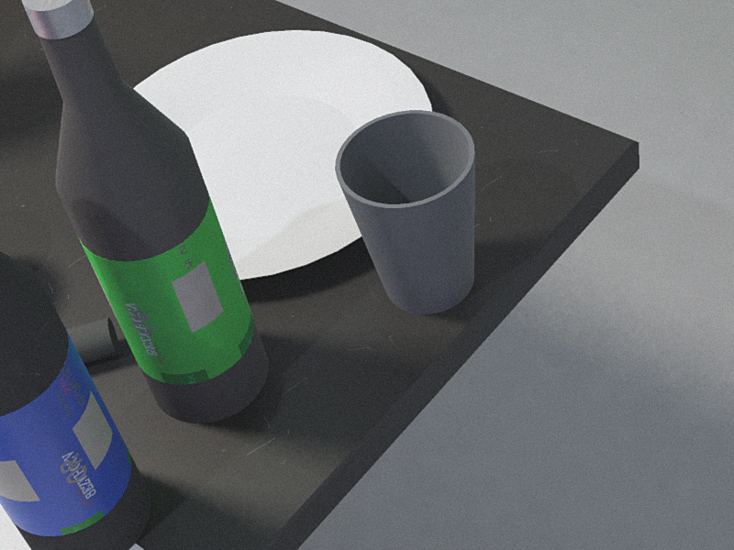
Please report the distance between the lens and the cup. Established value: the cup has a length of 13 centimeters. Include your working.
Physical span = 13.0 cm (given)
Edge pixels: (404, 111), (404, 310)
Apparent span = 310 - 111 = 199 px
Focal length: about 1380 px
Distance from the camera = focal length * physical span / apparent span = 1380 * 13.0 / 199 = 90.2 cm
